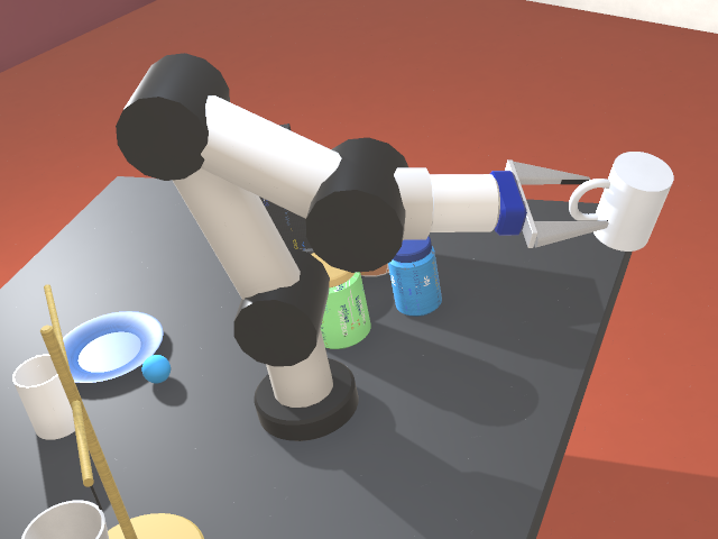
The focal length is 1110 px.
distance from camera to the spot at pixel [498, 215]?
The depth is 1188 mm.
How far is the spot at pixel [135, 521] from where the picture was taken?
Approximately 1323 mm.
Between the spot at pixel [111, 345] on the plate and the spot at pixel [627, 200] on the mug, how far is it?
It's about 816 mm.
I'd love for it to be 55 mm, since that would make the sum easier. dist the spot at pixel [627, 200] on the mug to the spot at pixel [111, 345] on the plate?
Around 816 mm, point to point.
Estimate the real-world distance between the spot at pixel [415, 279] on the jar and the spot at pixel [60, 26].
3503 mm
